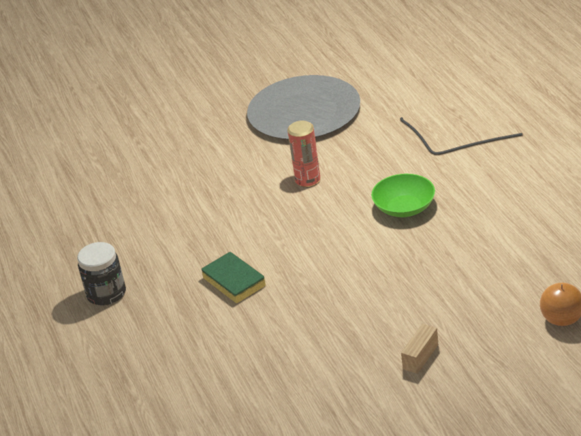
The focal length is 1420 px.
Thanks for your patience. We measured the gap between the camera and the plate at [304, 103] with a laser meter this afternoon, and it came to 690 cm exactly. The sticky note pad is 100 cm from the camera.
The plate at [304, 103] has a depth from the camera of 690 cm.
